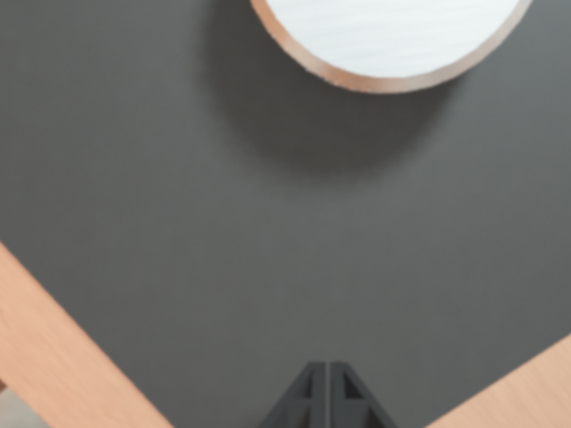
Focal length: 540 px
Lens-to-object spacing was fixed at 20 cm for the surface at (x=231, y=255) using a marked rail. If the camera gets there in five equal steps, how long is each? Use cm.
4 cm

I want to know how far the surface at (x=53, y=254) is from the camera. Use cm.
About 21 cm

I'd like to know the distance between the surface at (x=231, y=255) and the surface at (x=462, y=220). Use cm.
About 8 cm

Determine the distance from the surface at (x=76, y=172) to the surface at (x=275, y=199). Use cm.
About 7 cm

